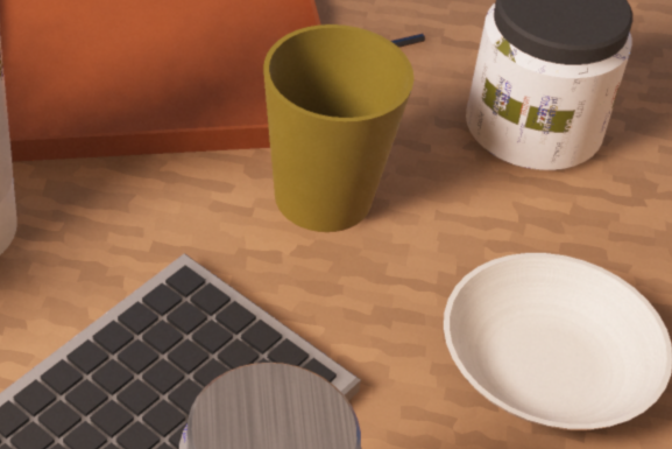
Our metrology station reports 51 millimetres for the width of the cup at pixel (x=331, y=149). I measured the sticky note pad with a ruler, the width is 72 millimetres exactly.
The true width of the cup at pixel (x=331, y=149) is 51 millimetres.
